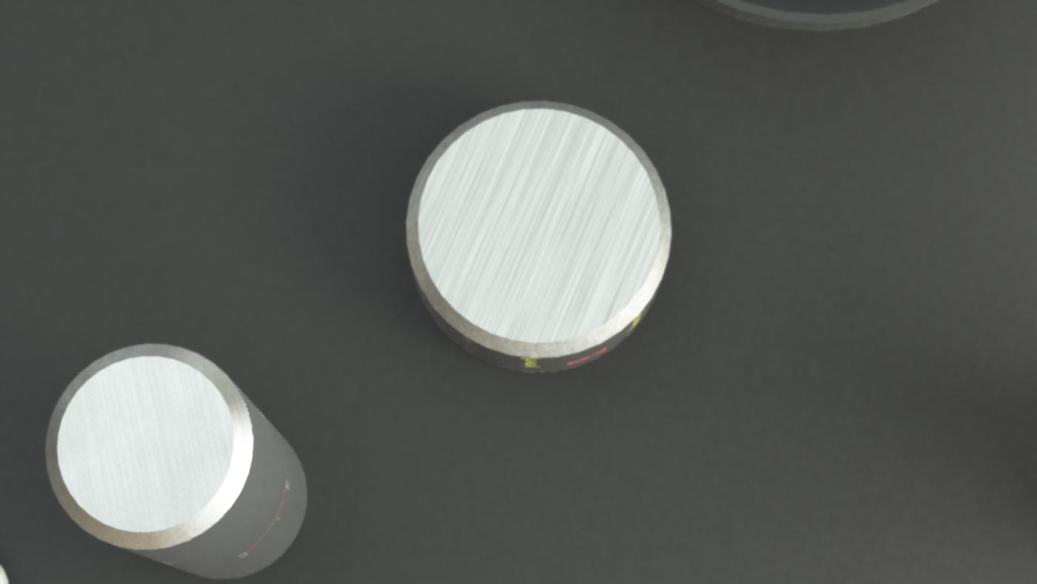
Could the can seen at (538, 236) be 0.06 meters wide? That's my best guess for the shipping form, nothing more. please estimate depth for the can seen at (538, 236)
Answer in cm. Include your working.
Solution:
Physical span ≈ 8.4 cm
Endpoints: (411, 263), (669, 208)
Span in pixels = √((669 − 411)² + (263 − 208)²) = 264 px
Focal length ≈ 1790 px
Depth = focal length × physical span ÷ span in pixels = 1790 × 8.4 ÷ 264 = 57.0 cm
